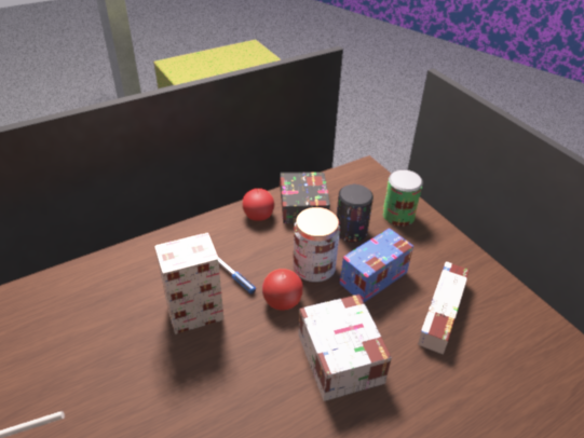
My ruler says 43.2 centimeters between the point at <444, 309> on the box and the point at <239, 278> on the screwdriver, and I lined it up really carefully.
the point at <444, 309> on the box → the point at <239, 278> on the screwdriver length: 43.2 centimeters
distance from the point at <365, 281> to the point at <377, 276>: 3.4 centimeters
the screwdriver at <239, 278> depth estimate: 116.5 centimeters
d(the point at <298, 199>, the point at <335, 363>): 47.9 centimeters
